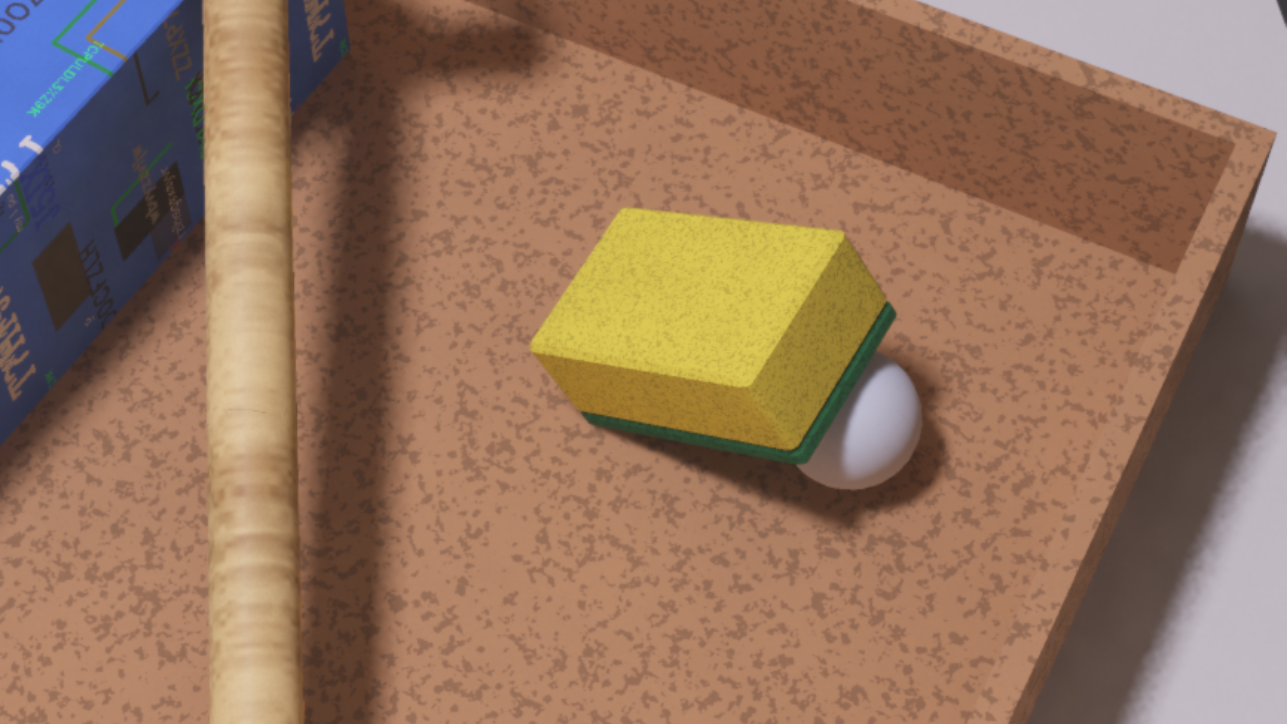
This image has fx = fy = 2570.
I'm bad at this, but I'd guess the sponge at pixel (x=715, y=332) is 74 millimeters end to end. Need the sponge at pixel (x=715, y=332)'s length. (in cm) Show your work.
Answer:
Distance from the camera: about 76.0 cm
Endpoints: (560, 297), (871, 358)
Size in pixels = sqrt((871 - 560)^2 + (358 - 297)^2) = 317 px
Actual size = distance from the camera * size in pixels / focal length = 76.0 * 317 / 2570 = 9.4 cm
